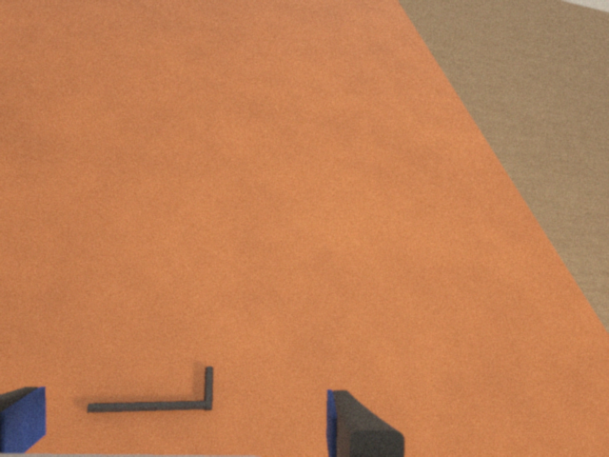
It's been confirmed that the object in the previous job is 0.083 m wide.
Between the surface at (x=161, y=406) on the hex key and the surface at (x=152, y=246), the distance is 0.113 m.
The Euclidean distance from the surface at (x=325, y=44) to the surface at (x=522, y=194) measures 1.697 m.
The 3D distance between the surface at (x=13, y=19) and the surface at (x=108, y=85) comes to 0.142 m.
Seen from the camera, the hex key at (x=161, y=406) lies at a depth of 0.231 m.
